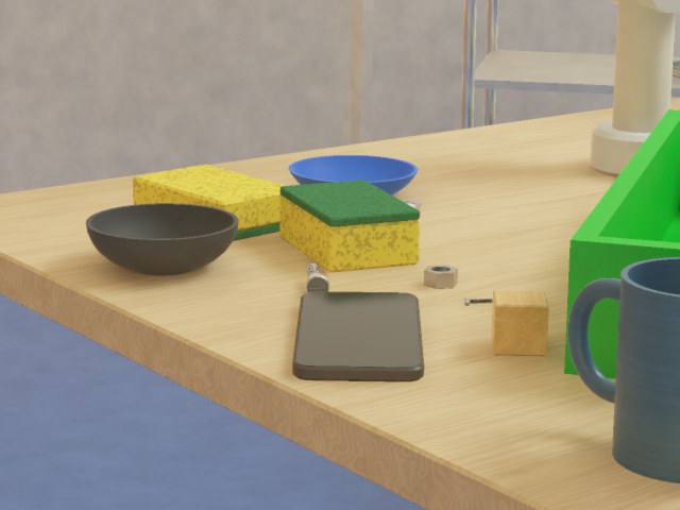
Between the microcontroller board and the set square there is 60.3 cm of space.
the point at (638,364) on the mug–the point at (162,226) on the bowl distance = 47.1 cm
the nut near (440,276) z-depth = 117.6 cm
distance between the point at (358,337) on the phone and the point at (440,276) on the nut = 13.8 cm
